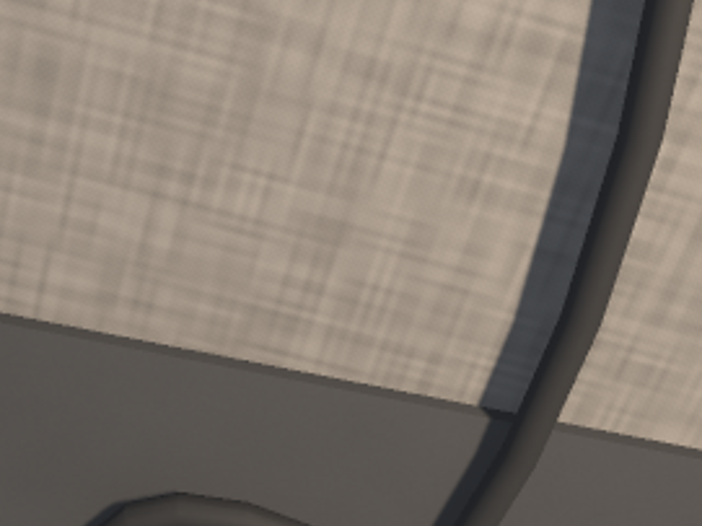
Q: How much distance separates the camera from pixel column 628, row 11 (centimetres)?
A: 16.6
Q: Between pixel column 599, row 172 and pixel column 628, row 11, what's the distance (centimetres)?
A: 2.2
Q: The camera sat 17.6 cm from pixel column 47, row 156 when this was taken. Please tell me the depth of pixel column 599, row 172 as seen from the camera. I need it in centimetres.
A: 17.6
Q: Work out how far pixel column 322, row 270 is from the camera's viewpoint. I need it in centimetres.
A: 18.4
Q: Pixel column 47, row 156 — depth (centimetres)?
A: 17.6
